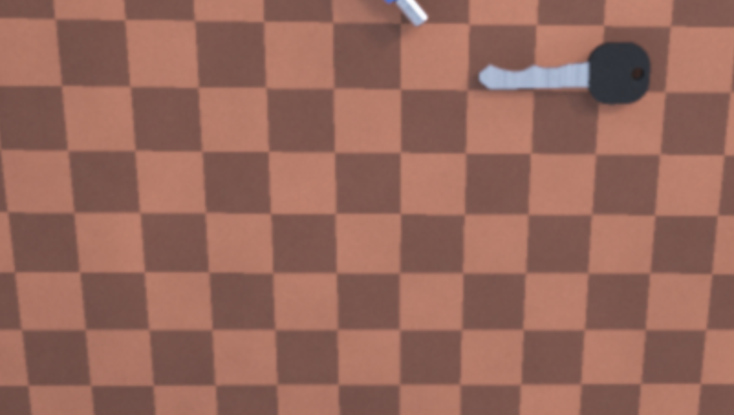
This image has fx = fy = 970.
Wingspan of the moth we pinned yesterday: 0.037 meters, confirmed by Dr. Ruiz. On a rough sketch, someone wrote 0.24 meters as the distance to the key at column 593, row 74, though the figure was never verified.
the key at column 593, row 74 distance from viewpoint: 0.282 meters
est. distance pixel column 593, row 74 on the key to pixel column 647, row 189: 0.043 meters
